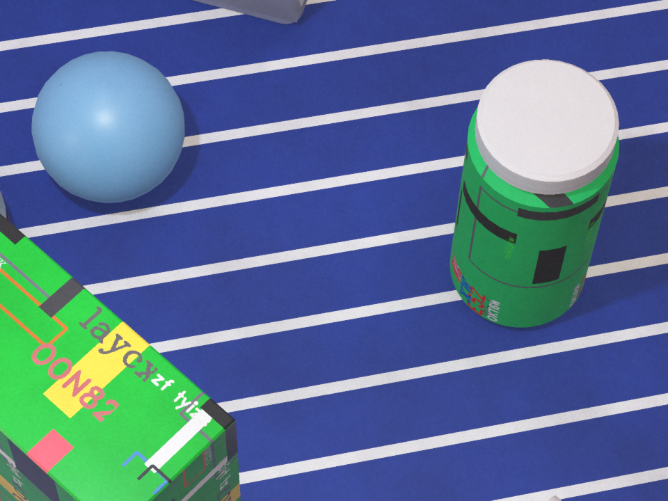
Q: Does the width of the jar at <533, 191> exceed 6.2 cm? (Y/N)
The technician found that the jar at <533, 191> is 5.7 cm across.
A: N.
